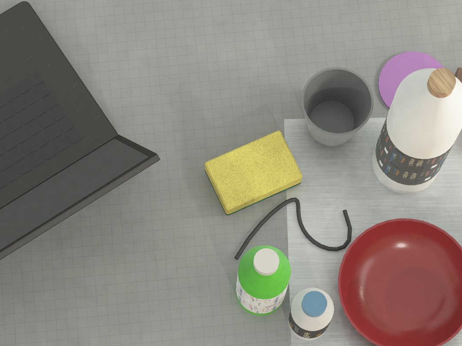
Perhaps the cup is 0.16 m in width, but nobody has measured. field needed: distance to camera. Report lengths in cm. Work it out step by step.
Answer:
Physical size ≈ 9.5 cm
Endpoints: (308, 128), (362, 77)
Size in the image = sqrt((362 - 308)^2 + (128 - 77)^2) = 74 px
Focal length ≈ 1520 px
Distance from the camera = focal length * physical size / size in the image = 1520 * 9.5 / 74 = 195.1 cm
